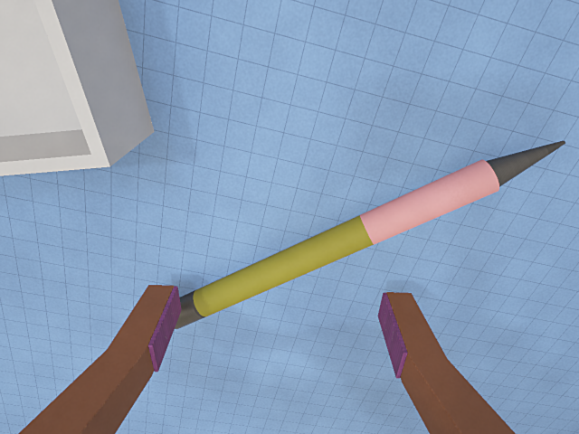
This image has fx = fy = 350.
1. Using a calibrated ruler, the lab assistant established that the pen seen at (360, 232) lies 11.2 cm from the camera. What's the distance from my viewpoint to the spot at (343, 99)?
10.2 cm
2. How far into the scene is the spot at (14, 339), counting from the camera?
14.8 cm
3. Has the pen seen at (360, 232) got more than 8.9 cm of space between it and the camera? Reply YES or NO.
YES
